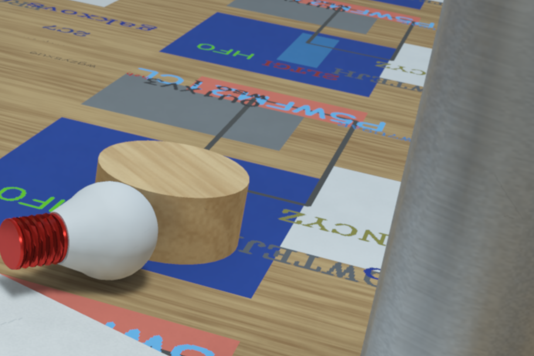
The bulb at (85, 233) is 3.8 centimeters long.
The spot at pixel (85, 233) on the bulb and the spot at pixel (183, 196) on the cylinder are 3.5 centimeters apart.
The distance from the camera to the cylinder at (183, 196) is 29.9 centimeters.
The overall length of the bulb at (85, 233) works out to 3.8 centimeters.
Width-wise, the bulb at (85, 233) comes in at 2 centimeters.
